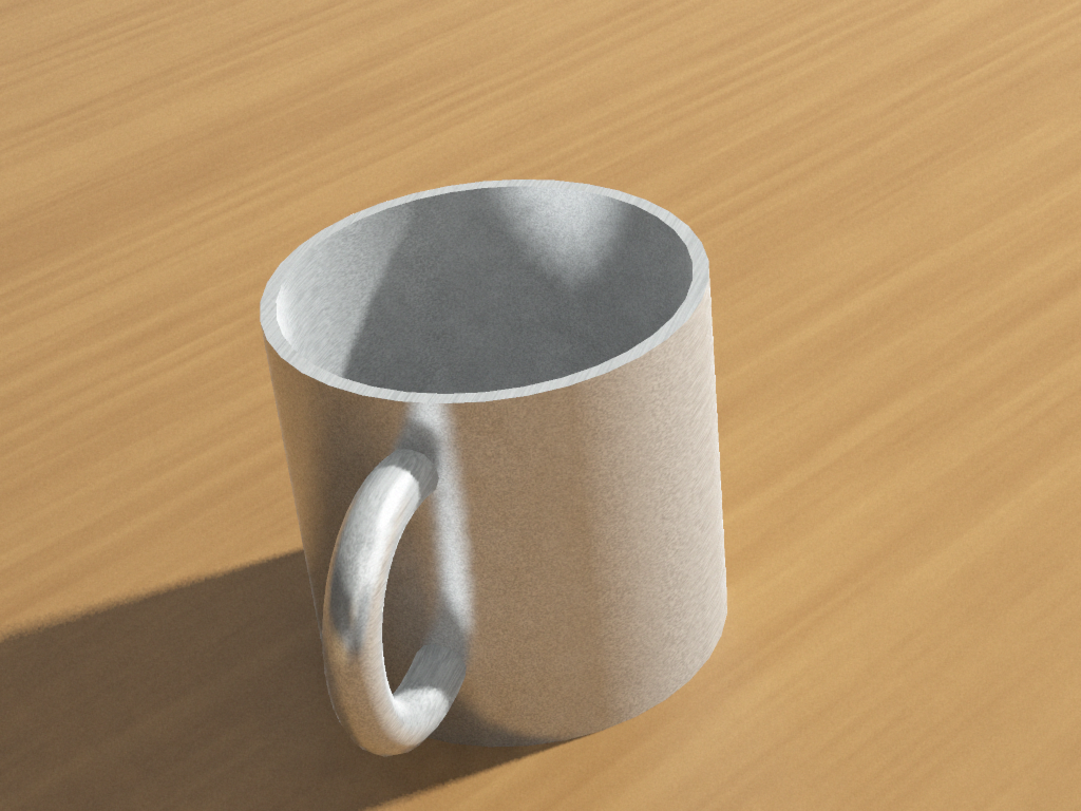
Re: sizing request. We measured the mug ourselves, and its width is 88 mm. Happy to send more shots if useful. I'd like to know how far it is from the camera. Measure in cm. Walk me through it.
True span = 8.8 cm (as stated)
Edges: (294, 493), (717, 433)
Apparent span = sqrt((717 - 294)^2 + (493 - 433)^2) = 427 px
Focal length: about 2070 px
Depth = focal length * true span / apparent span = 2070 * 8.8 / 427 = 42.7 cm
